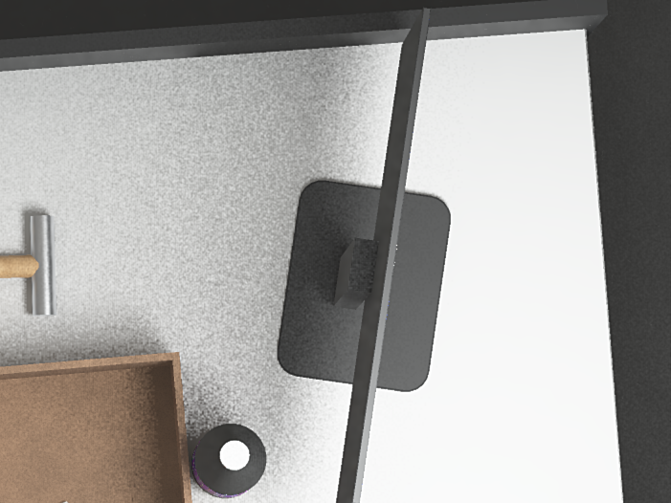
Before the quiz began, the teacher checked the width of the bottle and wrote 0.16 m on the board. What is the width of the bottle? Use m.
0.16 m.
